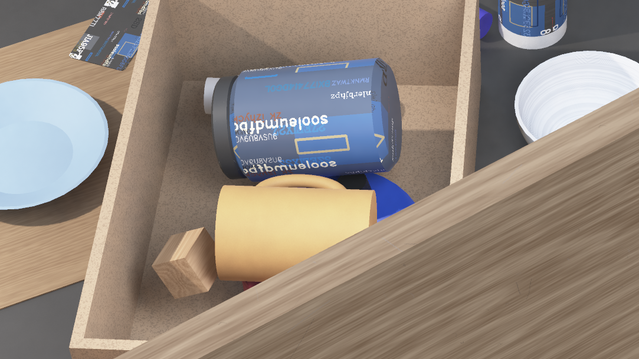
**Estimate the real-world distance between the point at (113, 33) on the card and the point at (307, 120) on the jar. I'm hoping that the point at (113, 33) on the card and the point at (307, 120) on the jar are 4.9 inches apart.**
11.9 inches

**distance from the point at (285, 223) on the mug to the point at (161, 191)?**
8.4 inches

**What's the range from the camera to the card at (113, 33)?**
69.9 inches

